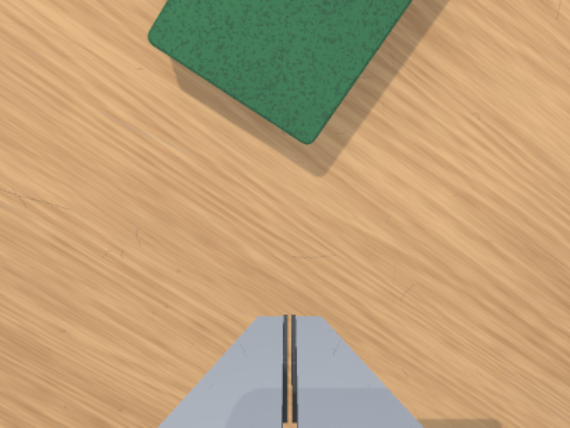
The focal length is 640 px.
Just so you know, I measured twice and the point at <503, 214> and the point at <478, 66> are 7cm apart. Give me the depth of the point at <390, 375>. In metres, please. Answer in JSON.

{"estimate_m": 0.323}

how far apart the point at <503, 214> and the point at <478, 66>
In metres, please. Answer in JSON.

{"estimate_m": 0.07}

